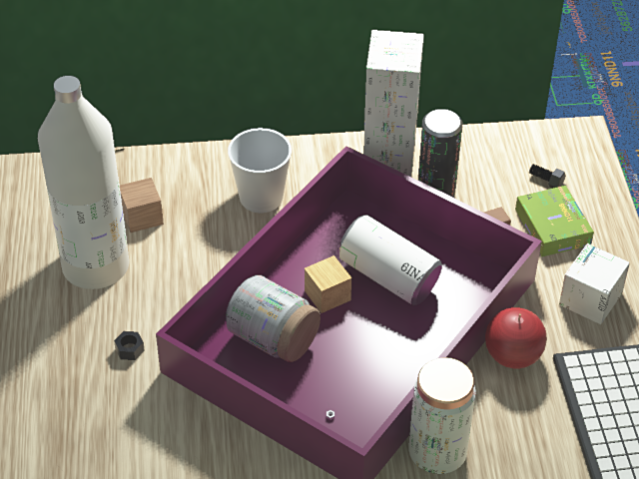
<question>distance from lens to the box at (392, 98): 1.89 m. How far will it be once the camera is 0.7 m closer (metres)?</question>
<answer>1.19</answer>
